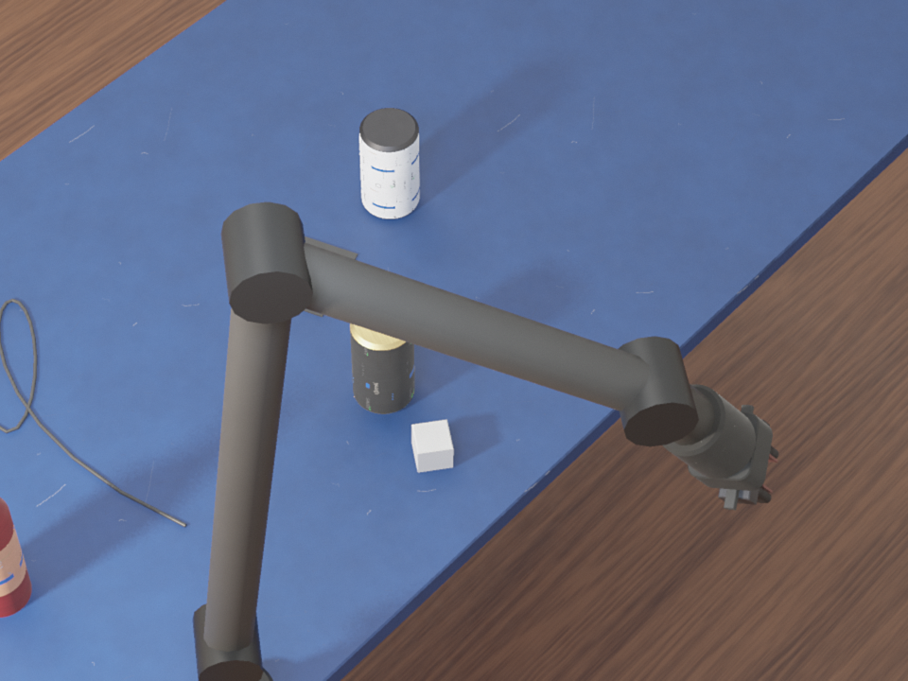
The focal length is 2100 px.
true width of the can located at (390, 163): 0.06 meters.
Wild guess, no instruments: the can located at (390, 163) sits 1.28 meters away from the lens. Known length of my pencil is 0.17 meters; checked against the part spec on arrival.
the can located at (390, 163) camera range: 2.32 meters.
